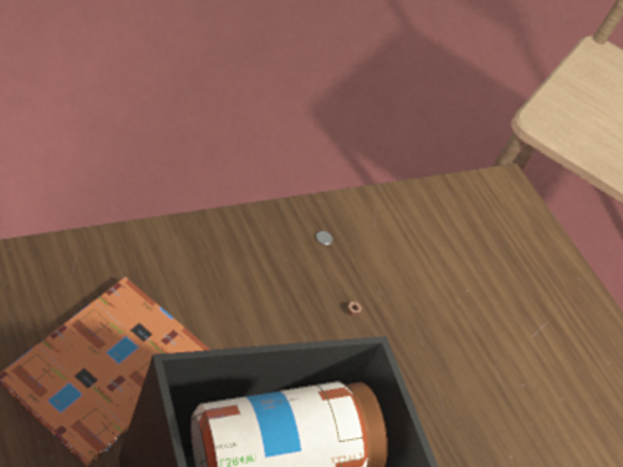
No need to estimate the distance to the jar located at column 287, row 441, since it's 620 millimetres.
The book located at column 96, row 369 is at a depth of 783 millimetres.
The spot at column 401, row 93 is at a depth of 2217 millimetres.
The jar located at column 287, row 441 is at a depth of 620 millimetres.
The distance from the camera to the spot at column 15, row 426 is 741 millimetres.
